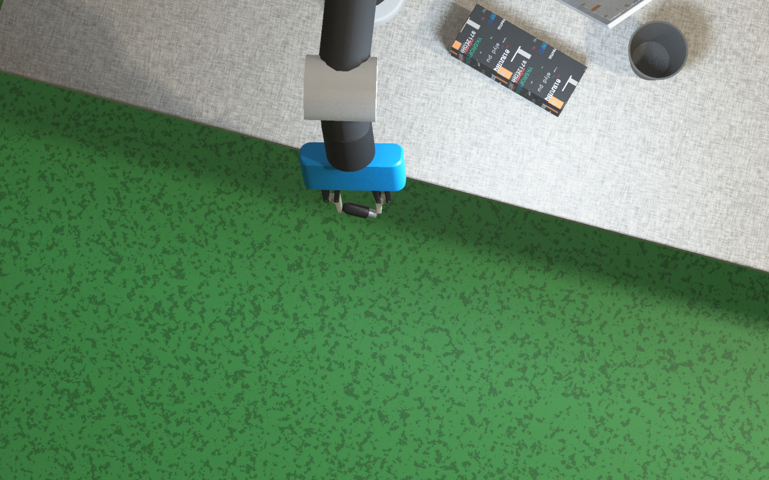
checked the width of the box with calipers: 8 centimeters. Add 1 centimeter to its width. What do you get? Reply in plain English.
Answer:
That would be 9 centimeters.
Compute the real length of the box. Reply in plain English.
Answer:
18 centimeters end to end.
